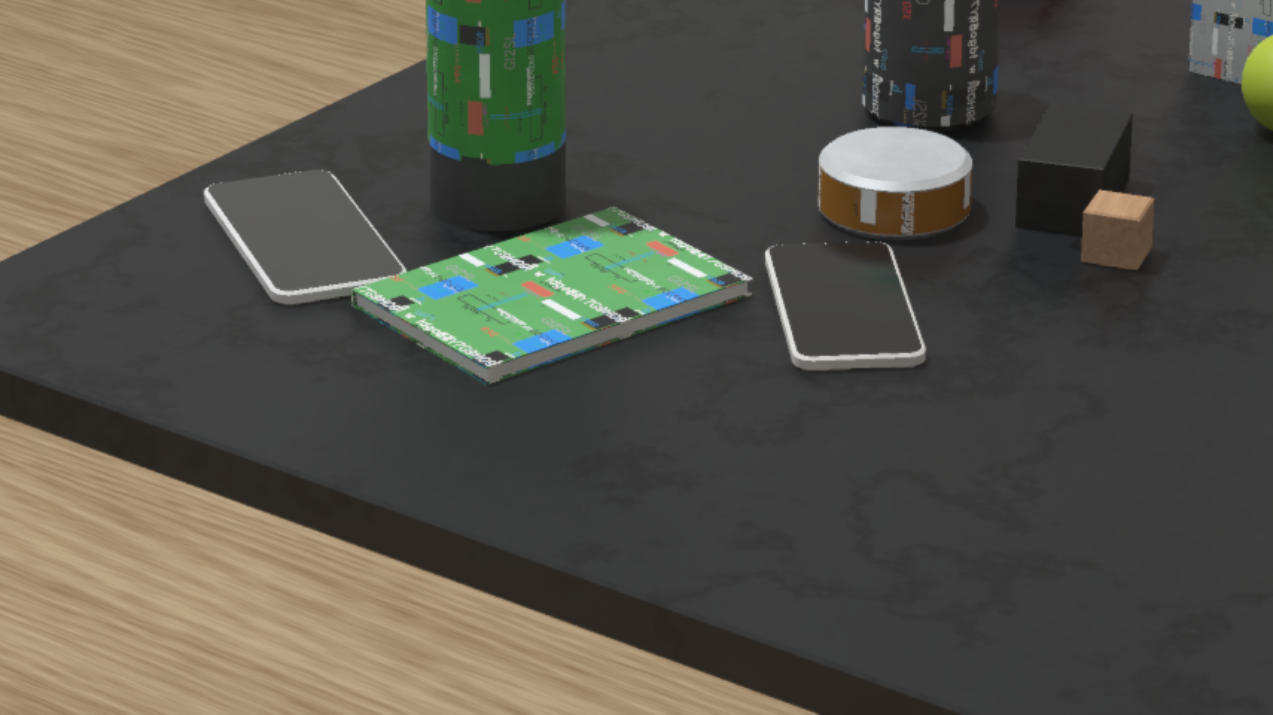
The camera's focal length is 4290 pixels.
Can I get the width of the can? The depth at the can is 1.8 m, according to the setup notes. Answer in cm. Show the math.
Depth ≈ 180.0 cm (as stated)
Endpoints: (819, 183), (971, 183)
Apparent size = 971 − 819 = 152 px
Actual size = depth × apparent size ÷ focal length = 180.0 × 152 ÷ 4290 = 6.4 cm
